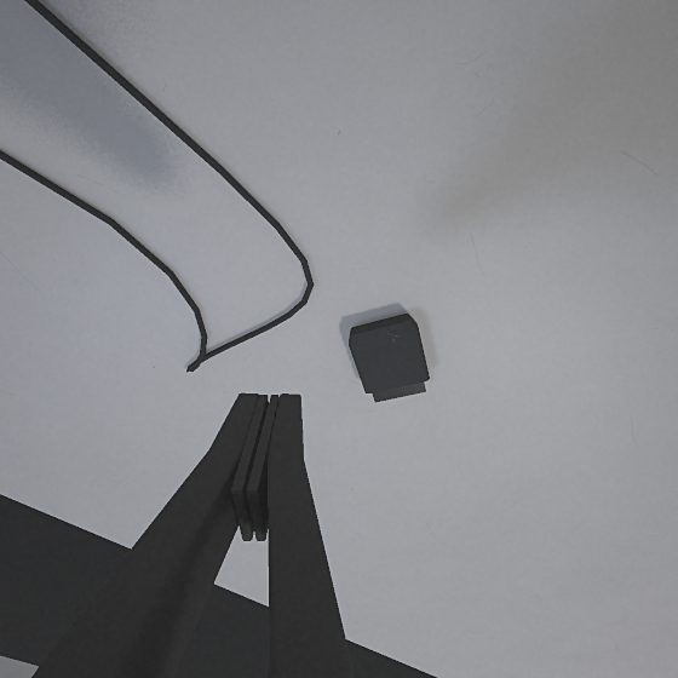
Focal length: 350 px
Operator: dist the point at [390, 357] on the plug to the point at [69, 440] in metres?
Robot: approximately 0.218 meters
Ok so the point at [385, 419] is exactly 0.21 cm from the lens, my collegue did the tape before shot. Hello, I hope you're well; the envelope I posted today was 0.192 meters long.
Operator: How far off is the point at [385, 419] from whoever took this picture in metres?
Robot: About 0.209 meters, going by the photo. Is 0.21 cm a typo?
